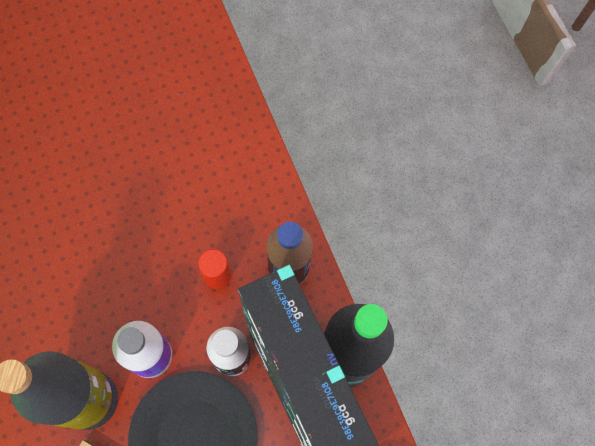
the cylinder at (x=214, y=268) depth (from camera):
96 centimeters
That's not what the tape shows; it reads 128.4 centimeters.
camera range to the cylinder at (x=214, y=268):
128.4 centimeters
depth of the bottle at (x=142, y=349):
117.8 centimeters
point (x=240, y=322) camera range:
135.7 centimeters
